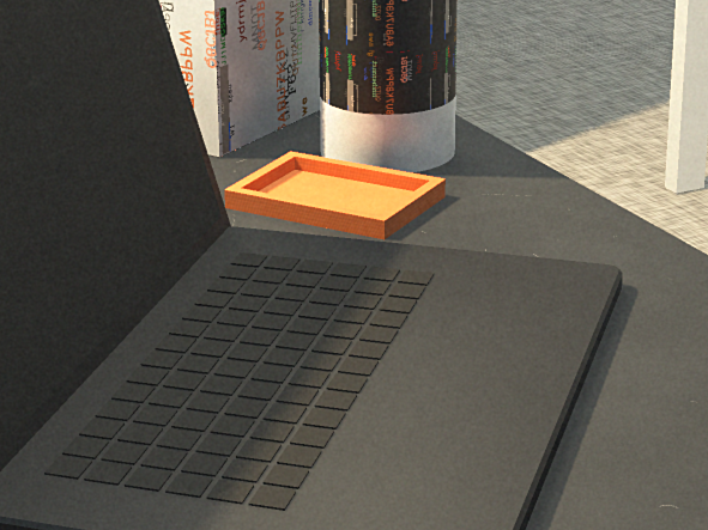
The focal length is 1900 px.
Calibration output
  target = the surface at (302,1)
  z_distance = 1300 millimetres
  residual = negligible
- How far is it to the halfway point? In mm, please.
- 650 mm
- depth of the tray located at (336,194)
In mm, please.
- 1185 mm
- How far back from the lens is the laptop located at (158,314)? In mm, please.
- 997 mm
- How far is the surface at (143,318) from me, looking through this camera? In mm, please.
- 991 mm
